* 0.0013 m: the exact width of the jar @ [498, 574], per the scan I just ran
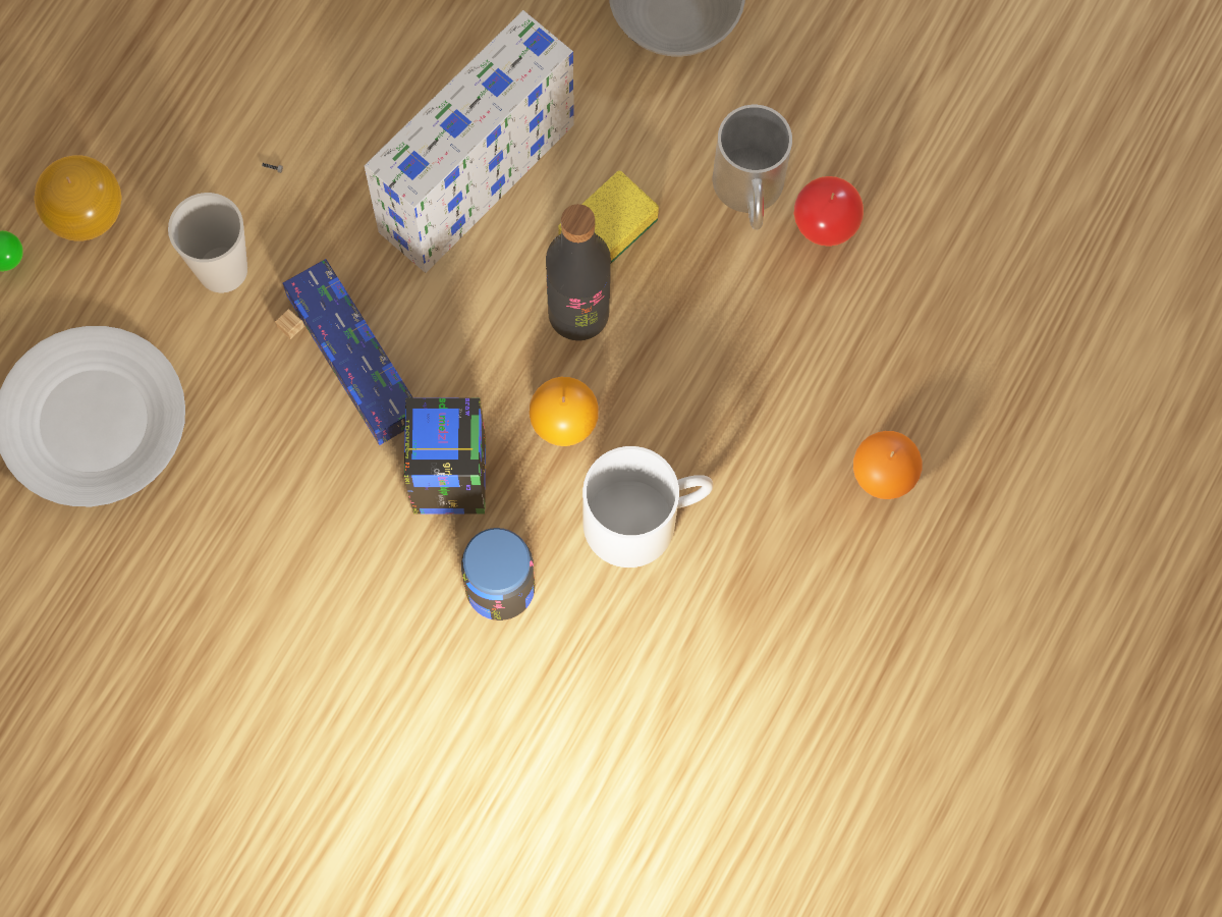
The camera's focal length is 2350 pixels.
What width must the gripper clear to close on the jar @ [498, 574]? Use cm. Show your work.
0.0013 m can't be right, so I'll go by the picture.
Distance from the camera ~ 211.1 cm
Edges: (462, 574), (534, 574)
Size in pixels = 534 - 462 = 72 px
Physical size = distance from the camera * size in pixels / focal length = 211.1 * 72 / 2350 = 6.5 cm
